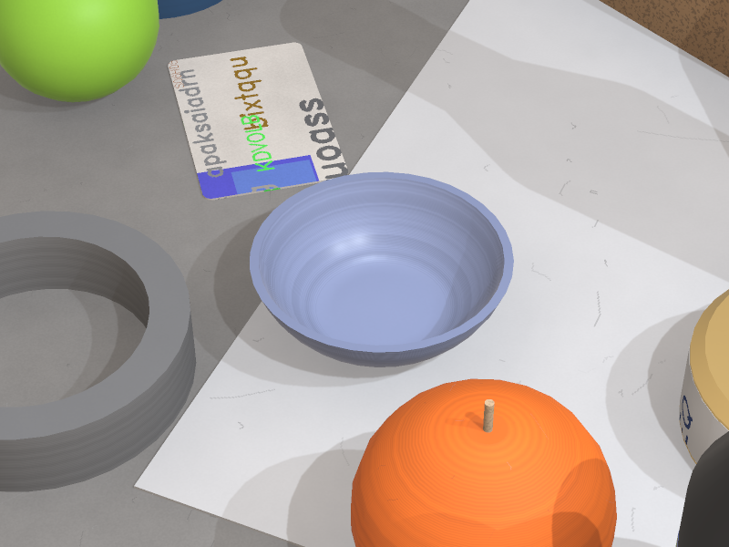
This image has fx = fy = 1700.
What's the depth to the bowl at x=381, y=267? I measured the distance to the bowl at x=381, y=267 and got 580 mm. 580 mm
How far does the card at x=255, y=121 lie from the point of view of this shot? 645 mm
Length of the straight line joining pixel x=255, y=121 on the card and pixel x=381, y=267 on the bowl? 98 mm
